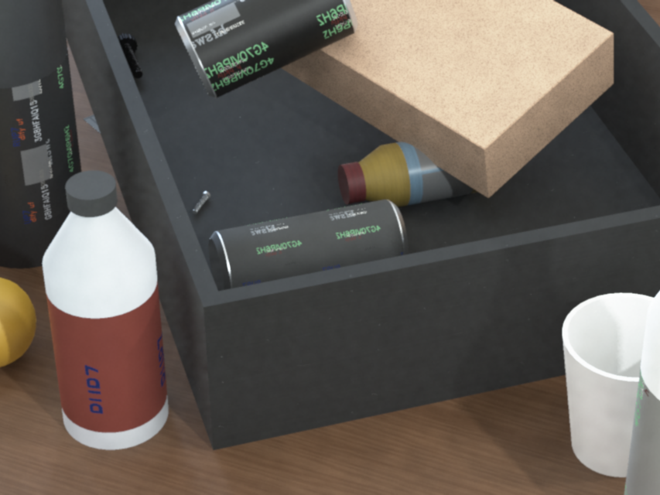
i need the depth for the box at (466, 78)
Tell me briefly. Depth: 132.2 centimetres.
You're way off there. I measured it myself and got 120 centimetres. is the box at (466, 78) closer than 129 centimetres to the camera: yes
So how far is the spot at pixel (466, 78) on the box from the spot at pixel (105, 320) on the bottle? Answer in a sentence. I get 32.7 centimetres.
